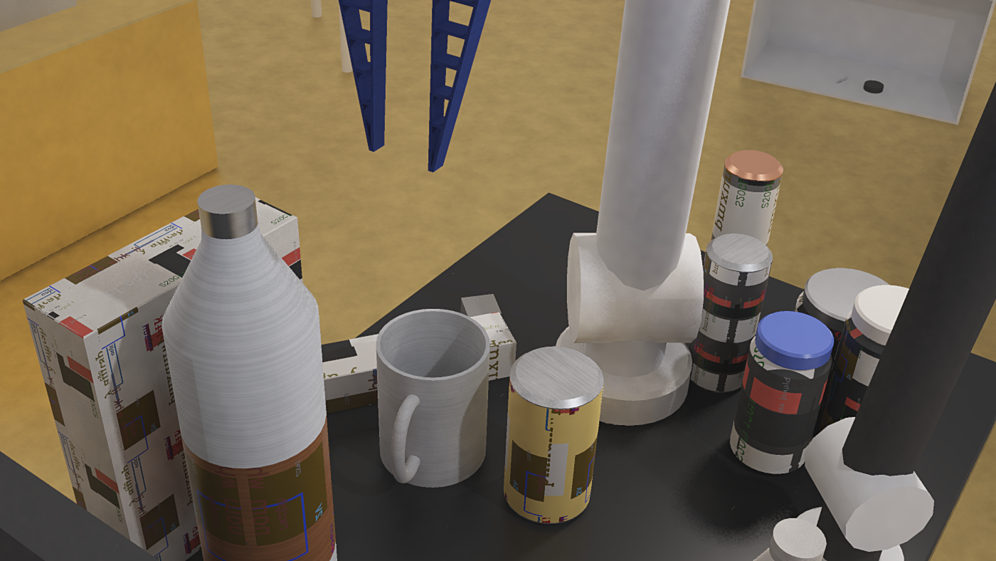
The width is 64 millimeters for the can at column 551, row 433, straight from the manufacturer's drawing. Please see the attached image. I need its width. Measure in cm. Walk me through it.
True size = 6.4 cm (your figure)
No estimate is needed, so the answer is 6.4 cm.
